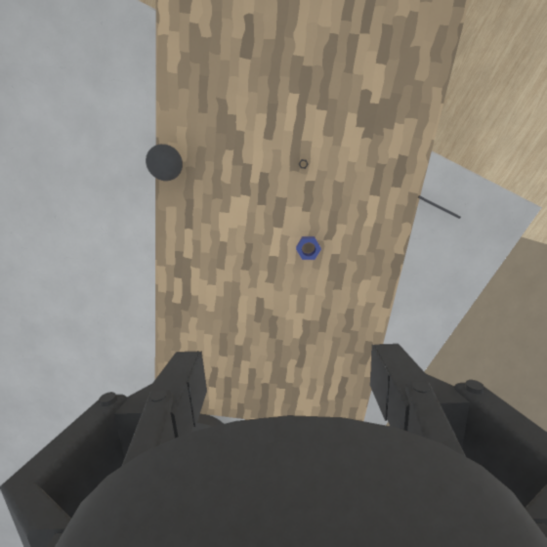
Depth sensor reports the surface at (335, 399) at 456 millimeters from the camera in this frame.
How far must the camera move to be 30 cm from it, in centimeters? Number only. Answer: 15.6
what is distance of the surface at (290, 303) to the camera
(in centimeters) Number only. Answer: 41.4
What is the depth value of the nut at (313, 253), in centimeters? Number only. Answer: 38.4
